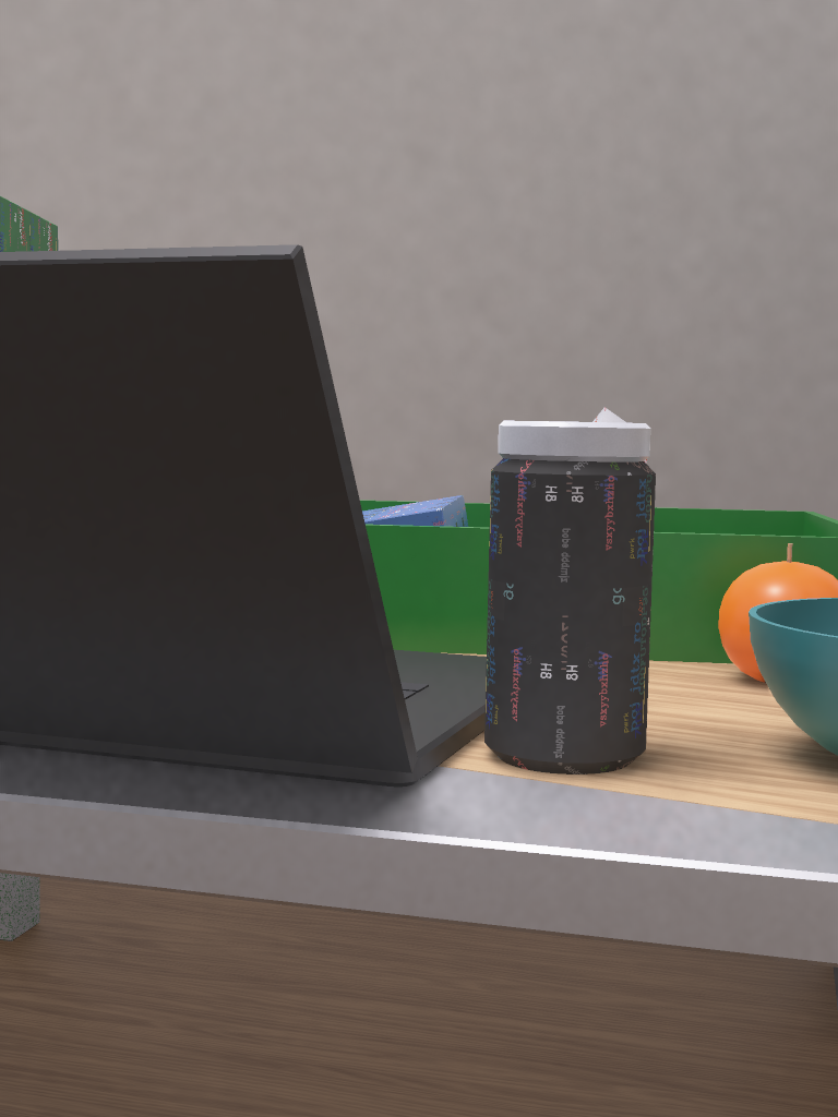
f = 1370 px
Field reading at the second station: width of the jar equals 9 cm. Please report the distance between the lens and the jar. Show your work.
Real size ≈ 9.0 cm (your figure)
Edge pixels: (487, 595), (650, 599)
Size in pixels = √((650 - 487)² + (599 - 595)²) = 163 px
Distance = focal length × real size / size in pixels = 1370 × 9.0 / 163 = 75.6 cm
